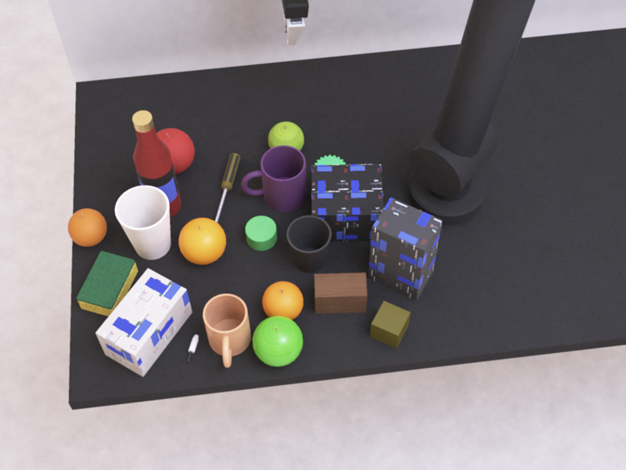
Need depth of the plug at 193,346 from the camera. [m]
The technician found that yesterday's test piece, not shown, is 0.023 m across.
1.47
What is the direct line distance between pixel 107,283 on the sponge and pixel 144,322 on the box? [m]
0.13
